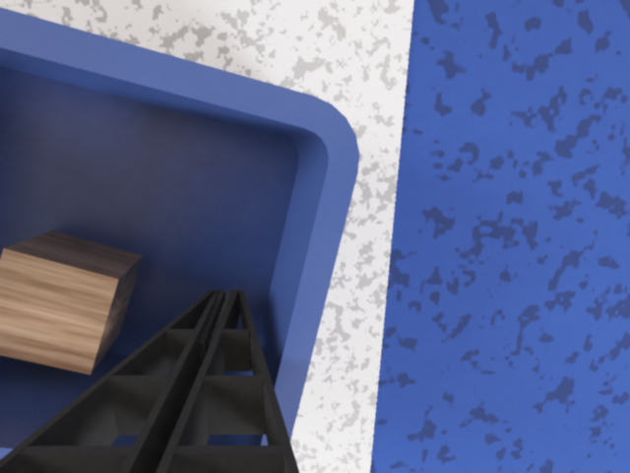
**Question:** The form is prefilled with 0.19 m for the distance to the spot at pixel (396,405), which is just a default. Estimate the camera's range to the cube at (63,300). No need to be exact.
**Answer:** Around 0.11 m.

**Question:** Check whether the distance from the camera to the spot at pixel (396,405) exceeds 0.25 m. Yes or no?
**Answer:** no

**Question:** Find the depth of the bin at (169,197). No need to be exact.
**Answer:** Approximately 0.13 m.

